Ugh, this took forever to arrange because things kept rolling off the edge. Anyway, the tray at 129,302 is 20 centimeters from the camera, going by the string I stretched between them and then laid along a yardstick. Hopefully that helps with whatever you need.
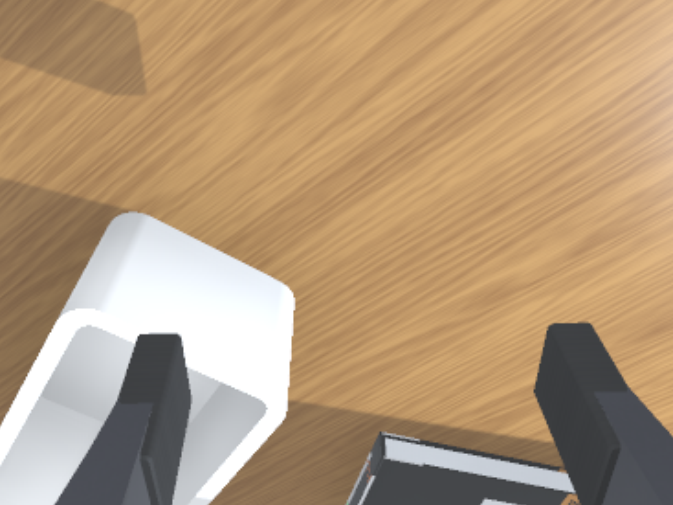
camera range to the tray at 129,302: 20 centimeters
